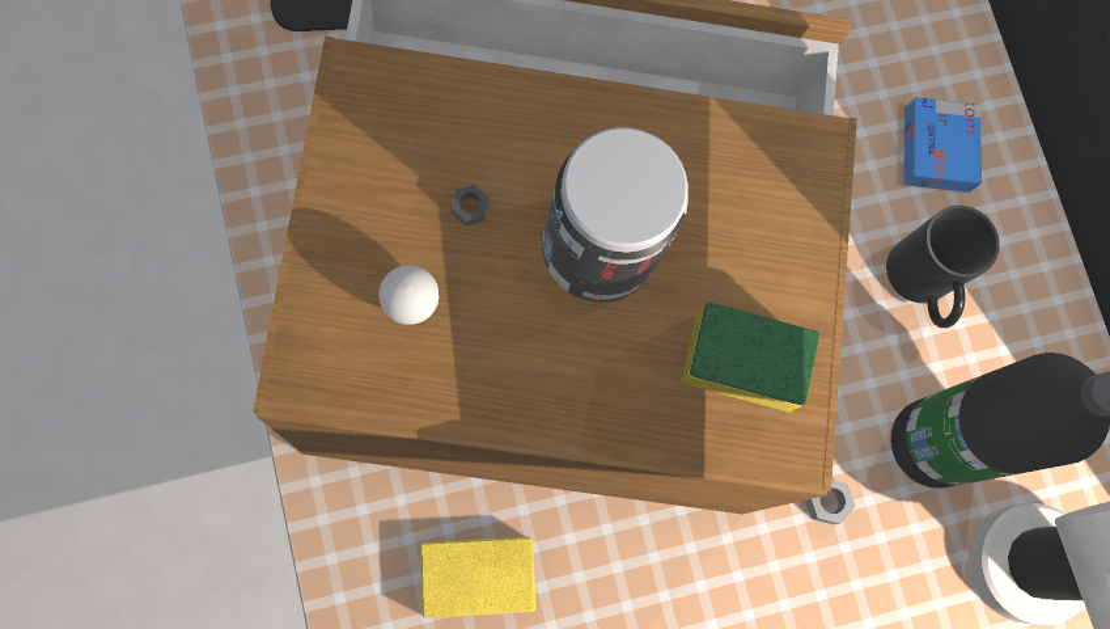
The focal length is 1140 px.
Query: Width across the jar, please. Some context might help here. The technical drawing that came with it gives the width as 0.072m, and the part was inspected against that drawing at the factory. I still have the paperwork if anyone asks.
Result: You said it's 0.072m.
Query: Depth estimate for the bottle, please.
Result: Depth: 0.753m.
